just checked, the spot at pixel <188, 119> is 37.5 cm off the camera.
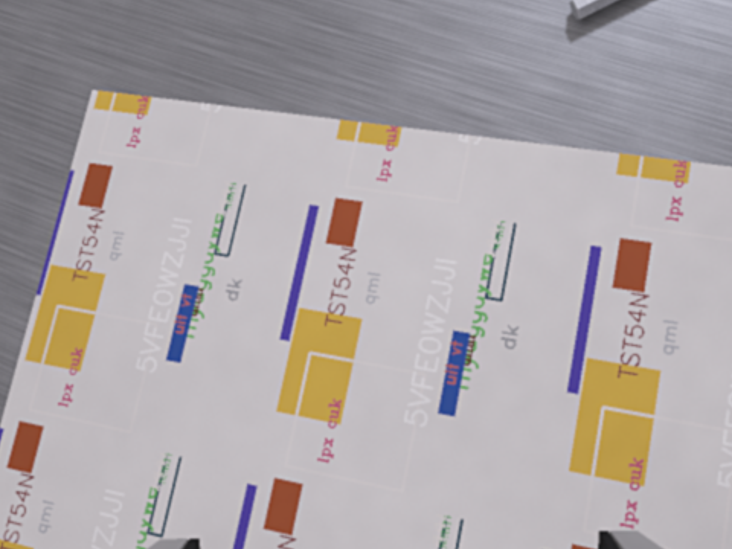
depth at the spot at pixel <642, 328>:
30.7 cm
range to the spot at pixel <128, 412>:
34.9 cm
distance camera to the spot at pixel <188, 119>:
37.5 cm
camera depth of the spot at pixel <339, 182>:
35.1 cm
